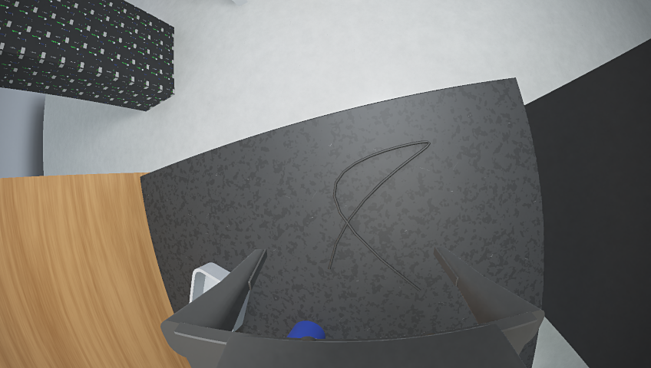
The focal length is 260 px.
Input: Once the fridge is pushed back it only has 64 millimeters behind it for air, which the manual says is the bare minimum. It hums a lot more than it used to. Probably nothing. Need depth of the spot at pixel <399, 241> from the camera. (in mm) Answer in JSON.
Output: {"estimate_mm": 402}
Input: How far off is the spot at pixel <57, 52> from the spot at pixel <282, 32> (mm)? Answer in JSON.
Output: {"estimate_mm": 1172}
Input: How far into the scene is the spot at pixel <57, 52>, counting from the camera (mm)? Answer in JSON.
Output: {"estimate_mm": 627}
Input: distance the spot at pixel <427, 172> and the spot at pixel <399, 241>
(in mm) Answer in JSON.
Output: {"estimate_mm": 117}
